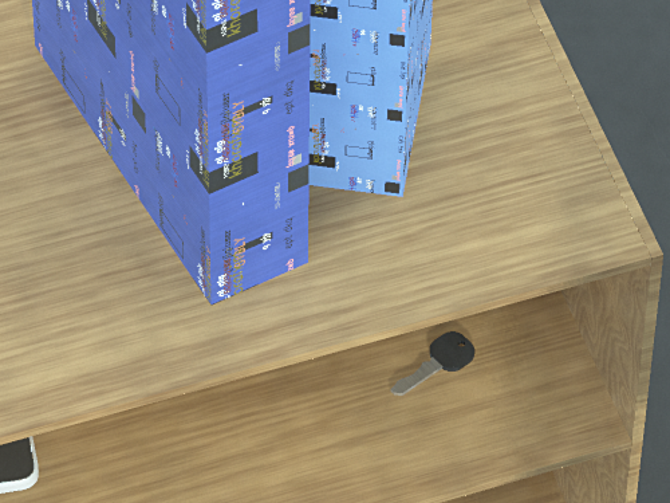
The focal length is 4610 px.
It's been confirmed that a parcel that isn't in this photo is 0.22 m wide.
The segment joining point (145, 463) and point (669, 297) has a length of 0.56 m.
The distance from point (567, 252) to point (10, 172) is 0.28 m.
